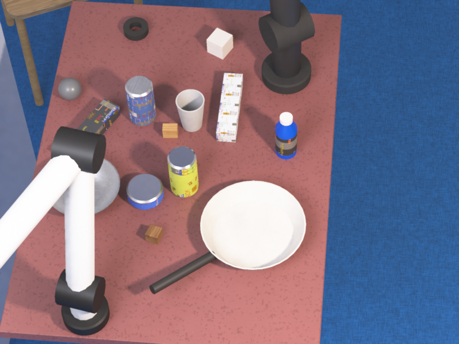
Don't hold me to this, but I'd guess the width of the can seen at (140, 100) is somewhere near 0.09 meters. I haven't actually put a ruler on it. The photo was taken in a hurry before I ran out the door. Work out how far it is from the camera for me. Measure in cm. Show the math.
True size ≈ 6.4 cm
Edge pixels: (127, 102), (154, 99)
Size in pixels = √((154 − 127)² + (102 − 99)²) = 27 px
Focal length ≈ 1330 px
Distance = focal length × true size / size in pixels = 1330 × 6.4 / 27 = 315.3 cm
